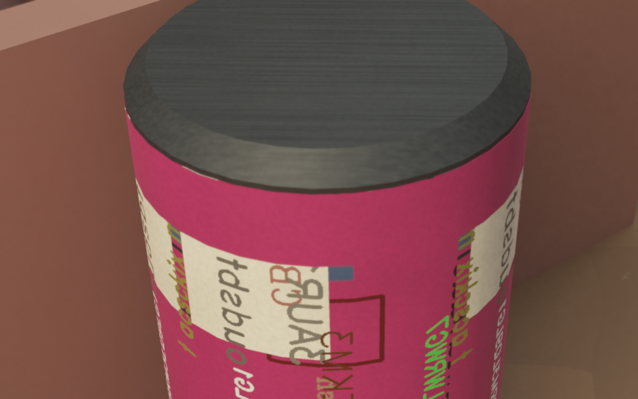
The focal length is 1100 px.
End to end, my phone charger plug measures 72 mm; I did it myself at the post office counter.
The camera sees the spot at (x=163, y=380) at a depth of 246 mm.
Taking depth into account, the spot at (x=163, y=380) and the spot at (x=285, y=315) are 86 mm apart.
